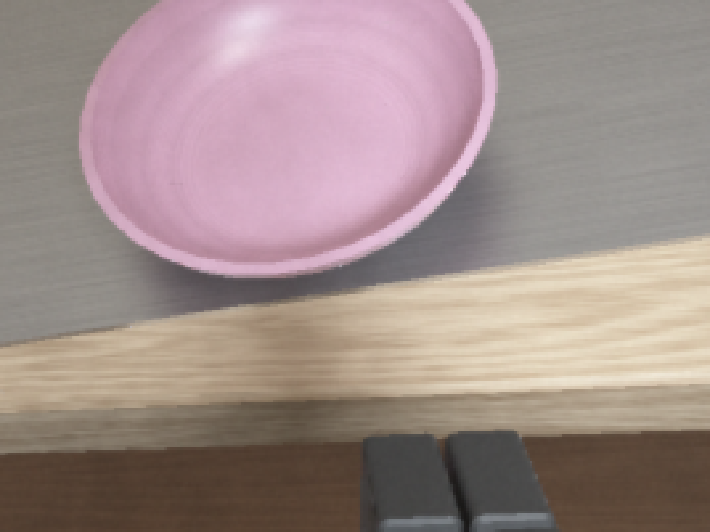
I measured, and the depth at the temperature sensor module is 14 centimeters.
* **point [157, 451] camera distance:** 129 centimeters
